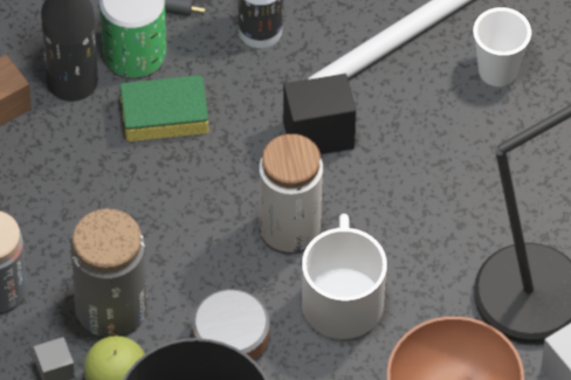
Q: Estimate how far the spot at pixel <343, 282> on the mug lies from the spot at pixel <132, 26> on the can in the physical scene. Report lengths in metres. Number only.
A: 0.38
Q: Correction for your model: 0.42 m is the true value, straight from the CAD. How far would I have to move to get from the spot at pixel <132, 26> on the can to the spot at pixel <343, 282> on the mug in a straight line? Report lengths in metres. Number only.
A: 0.42
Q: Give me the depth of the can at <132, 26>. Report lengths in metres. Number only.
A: 4.44
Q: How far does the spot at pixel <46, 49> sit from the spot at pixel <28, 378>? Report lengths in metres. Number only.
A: 0.43
